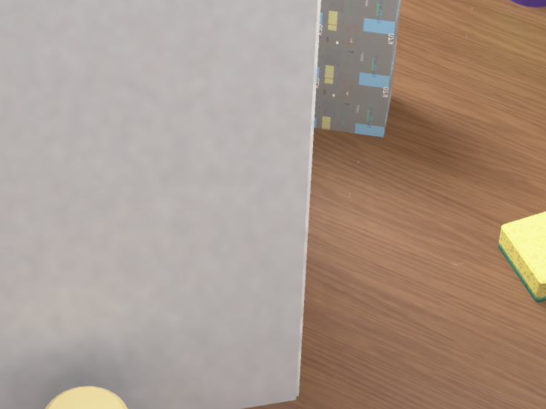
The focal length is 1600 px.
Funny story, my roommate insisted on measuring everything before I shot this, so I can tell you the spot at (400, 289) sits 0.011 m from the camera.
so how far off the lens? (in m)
About 1.416 m, going by the photo. Is 0.011 m a typo?

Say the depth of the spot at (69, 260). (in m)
1.144 m.

